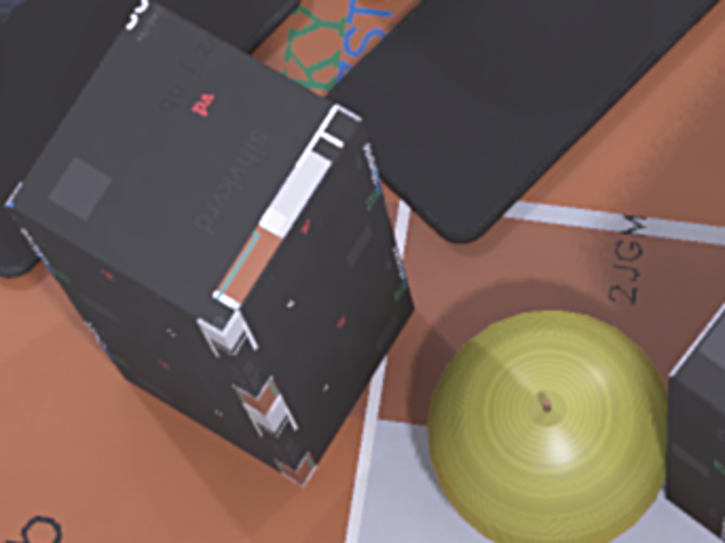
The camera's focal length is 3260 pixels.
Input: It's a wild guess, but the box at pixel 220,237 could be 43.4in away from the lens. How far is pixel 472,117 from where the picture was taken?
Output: 43.1in
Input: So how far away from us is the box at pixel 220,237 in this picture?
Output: 34.5in
